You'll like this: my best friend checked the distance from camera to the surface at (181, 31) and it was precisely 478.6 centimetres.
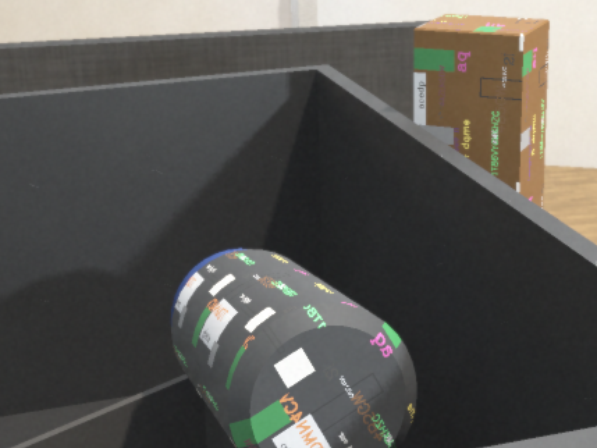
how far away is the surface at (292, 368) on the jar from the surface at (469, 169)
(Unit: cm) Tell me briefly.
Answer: It comes to 14.3 centimetres.
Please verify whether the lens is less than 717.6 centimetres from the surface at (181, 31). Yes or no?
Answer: yes
